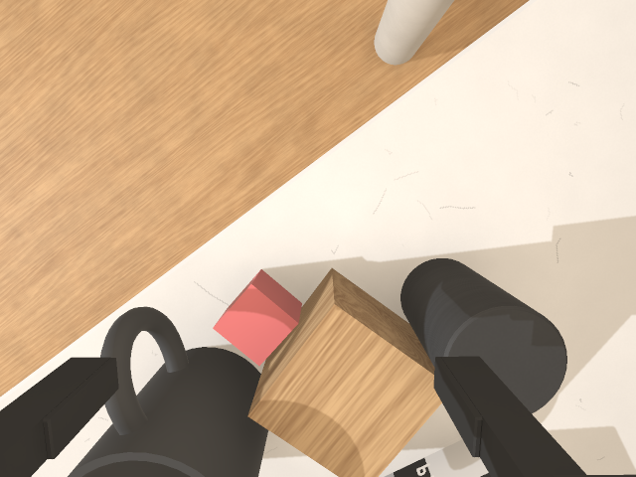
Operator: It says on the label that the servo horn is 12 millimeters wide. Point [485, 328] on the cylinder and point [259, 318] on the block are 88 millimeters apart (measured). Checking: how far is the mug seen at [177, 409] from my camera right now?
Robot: 142 millimeters.
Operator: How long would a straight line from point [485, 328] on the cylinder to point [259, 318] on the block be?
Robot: 88 millimeters.
